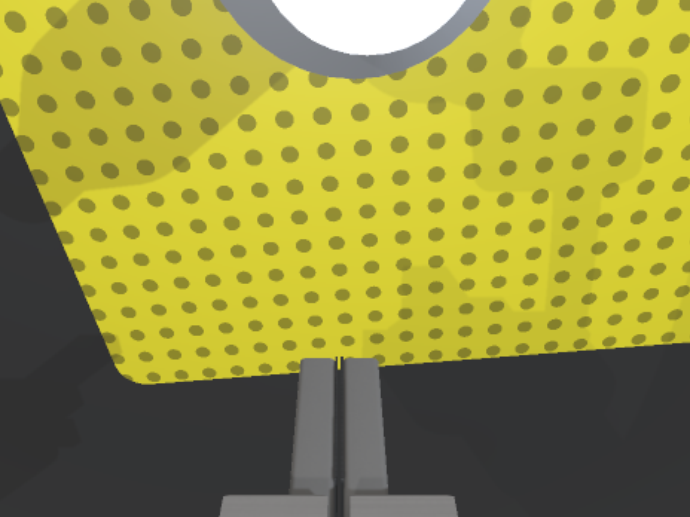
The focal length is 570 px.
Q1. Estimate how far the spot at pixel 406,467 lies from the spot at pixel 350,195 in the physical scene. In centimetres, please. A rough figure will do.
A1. 20 centimetres or so.

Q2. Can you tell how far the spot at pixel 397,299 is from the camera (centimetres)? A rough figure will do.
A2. The camera is 28 centimetres from the spot at pixel 397,299.

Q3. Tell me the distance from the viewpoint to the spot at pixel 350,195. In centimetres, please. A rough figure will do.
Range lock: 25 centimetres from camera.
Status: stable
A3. The answer is 25 centimetres.

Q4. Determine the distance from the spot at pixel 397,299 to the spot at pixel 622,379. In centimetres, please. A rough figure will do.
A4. Straight line: 14 centimetres.

